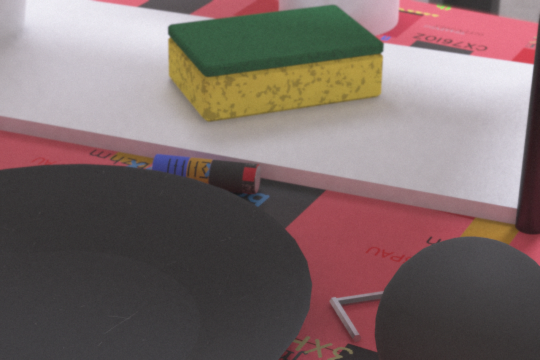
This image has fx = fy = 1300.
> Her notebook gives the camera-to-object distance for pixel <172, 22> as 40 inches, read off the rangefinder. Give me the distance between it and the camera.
40 inches.
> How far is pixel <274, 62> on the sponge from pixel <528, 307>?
14 inches.
